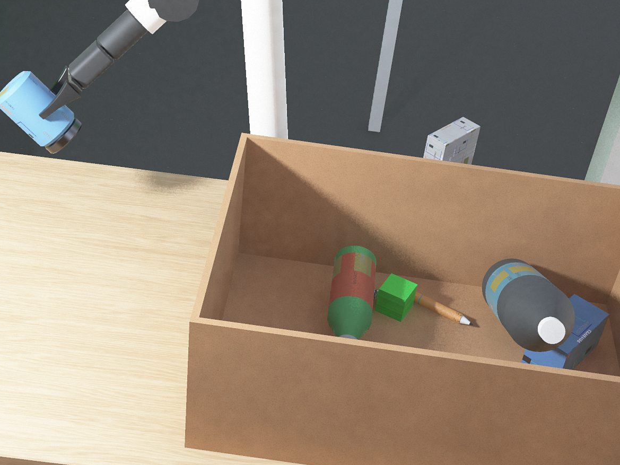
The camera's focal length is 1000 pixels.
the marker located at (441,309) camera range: 1.5 metres
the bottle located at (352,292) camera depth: 1.4 metres
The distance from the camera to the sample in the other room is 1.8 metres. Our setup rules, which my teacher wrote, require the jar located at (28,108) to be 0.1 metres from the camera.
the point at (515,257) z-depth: 1.5 metres
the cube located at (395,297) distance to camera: 1.5 metres
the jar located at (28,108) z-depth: 1.4 metres
